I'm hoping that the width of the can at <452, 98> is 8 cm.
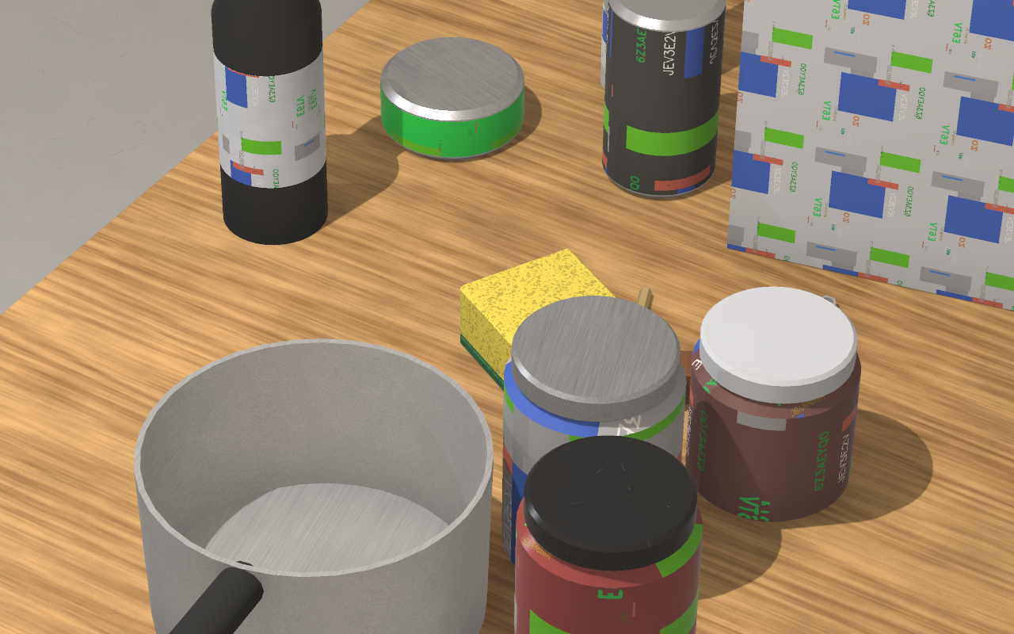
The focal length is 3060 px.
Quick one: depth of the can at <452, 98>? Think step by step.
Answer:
True size ≈ 8.4 cm
Edges: (380, 98), (524, 98)
Size in the image = 524 - 380 = 144 px
Distance from the camera = focal length * true size / size in the image = 3060 * 8.4 / 144 = 178.5 cm
